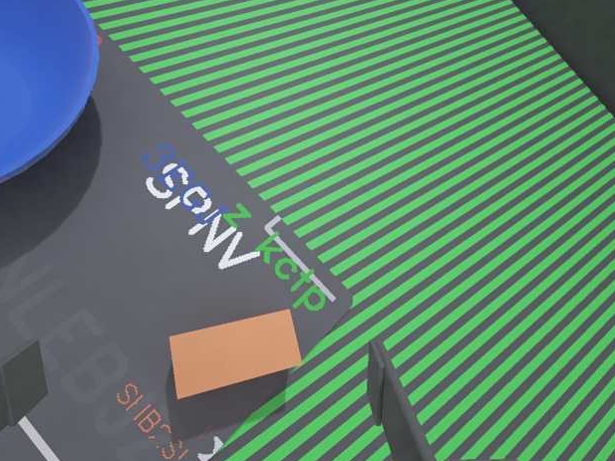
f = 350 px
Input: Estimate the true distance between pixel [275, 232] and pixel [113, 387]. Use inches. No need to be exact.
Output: 5
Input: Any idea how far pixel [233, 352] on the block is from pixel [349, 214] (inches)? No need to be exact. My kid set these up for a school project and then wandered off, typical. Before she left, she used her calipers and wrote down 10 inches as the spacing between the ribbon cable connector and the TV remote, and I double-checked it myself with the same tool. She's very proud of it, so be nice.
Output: 5
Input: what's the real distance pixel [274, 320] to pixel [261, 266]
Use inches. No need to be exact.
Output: 2
